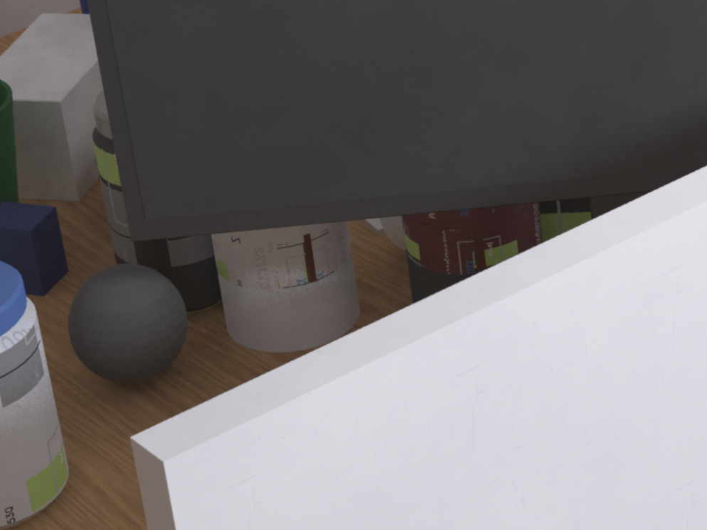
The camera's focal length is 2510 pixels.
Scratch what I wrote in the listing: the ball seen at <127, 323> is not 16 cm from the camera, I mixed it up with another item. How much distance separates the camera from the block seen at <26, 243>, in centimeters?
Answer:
about 146.4 centimetres
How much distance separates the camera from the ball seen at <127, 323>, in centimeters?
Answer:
about 133.9 centimetres
